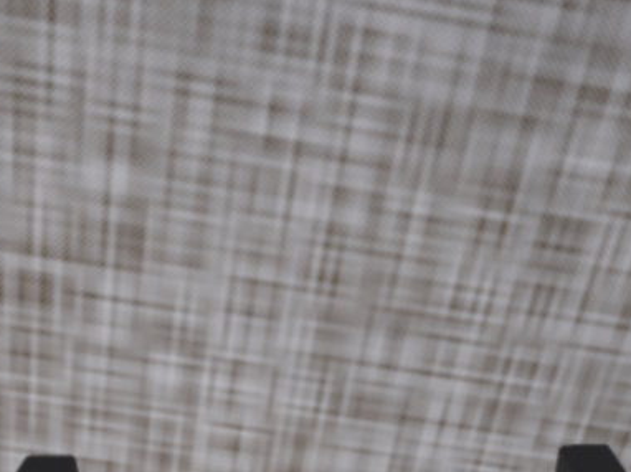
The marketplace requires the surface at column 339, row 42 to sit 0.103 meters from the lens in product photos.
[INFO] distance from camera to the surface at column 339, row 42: 0.145 meters
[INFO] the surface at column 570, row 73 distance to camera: 0.147 meters
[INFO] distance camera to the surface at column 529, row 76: 0.147 meters
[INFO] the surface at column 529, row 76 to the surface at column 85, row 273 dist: 0.126 meters
